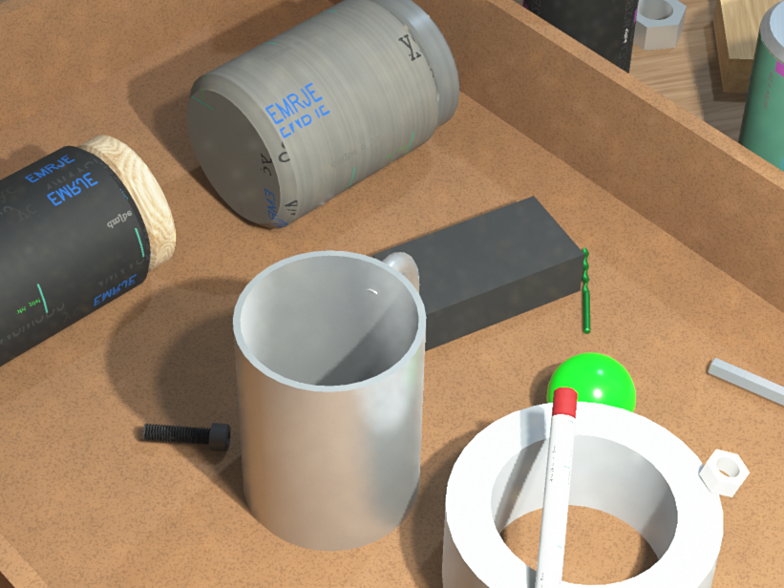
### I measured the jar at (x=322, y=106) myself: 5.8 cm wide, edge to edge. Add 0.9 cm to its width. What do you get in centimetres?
It works out to 6.7 cm.

